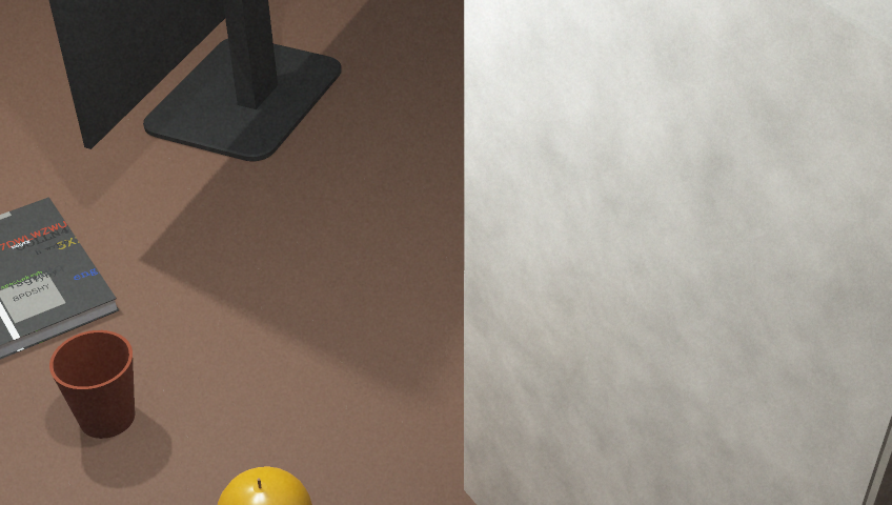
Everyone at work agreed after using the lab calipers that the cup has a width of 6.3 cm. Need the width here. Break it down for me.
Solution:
Actual size ≈ 6.3 cm (your figure)
No estimate is needed, so the answer is 6.3 cm.
